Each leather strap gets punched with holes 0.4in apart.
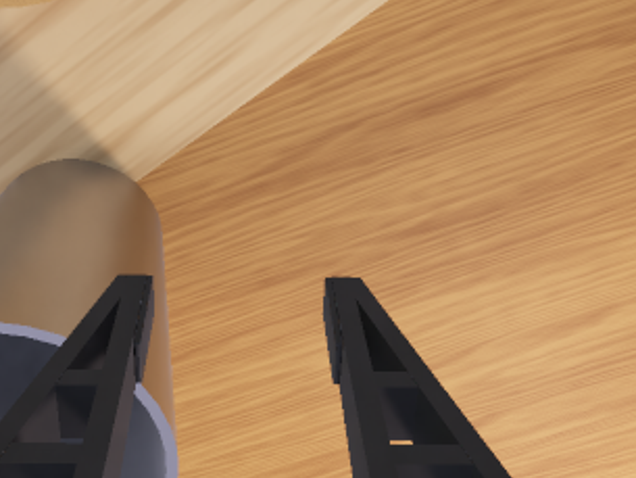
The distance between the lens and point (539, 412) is 14.2in.
